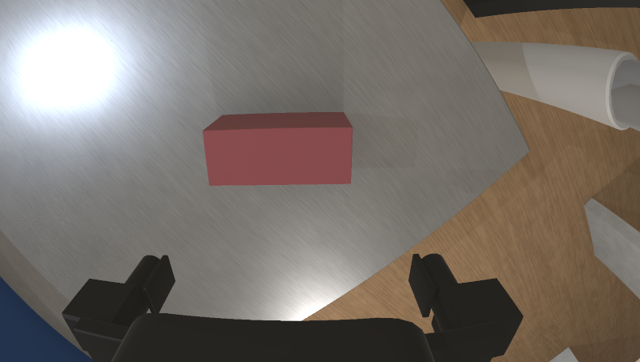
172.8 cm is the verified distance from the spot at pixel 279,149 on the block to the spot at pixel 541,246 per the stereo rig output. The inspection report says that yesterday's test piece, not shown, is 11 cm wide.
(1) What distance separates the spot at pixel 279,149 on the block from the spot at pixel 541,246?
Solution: It's 172.8 cm.
